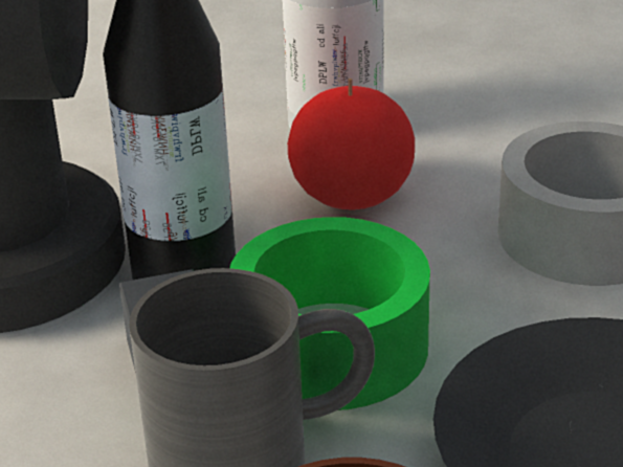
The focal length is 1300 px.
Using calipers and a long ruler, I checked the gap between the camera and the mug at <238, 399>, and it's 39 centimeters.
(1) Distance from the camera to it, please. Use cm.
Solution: 39 centimeters.
